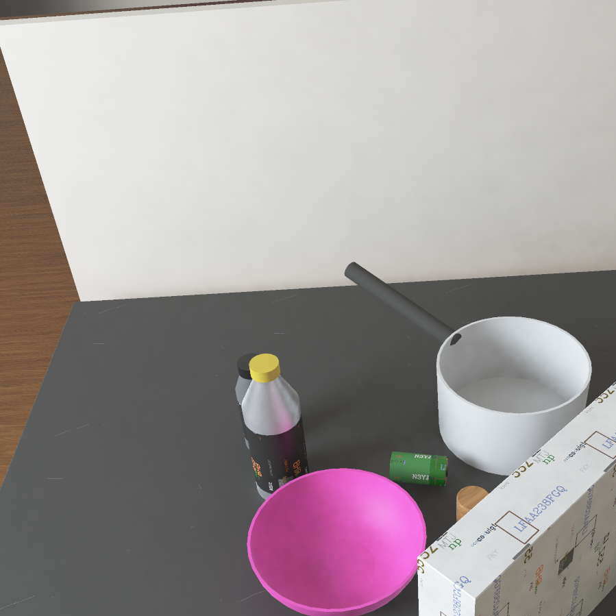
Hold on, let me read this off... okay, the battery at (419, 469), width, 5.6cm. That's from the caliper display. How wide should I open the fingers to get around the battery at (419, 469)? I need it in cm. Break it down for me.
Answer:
Actual size ~ 5.6 cm (your figure)
There's nothing to calculate: the width is 5.6 cm.
